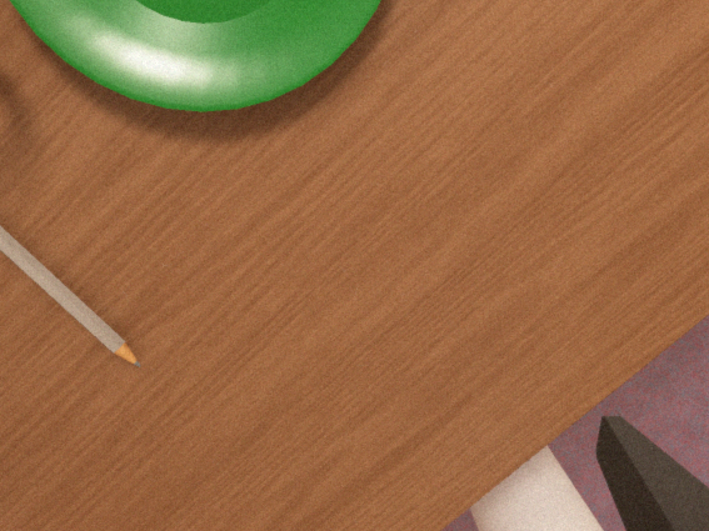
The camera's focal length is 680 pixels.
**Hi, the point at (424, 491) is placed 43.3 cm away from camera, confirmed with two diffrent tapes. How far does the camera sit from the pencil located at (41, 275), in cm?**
36.7

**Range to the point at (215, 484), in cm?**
42

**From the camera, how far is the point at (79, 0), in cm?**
33

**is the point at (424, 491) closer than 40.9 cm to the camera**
no

